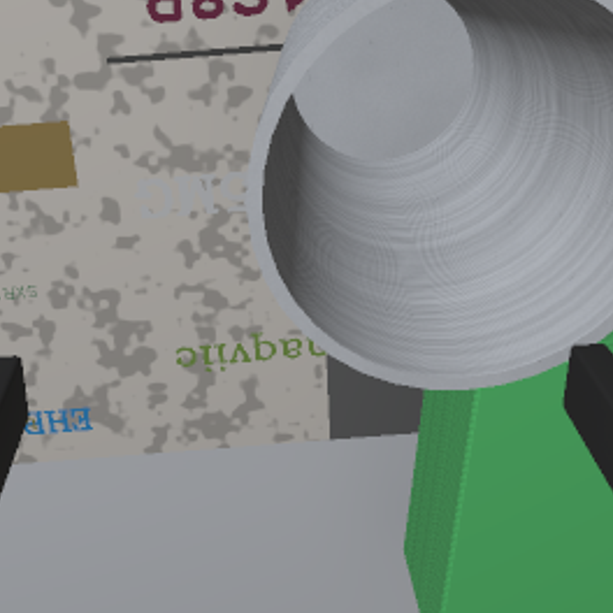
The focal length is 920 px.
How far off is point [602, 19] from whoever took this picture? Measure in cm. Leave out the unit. 17.1
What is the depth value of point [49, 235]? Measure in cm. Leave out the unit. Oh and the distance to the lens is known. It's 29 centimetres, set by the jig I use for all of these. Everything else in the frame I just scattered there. 29
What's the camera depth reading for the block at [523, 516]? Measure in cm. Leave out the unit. 28.5
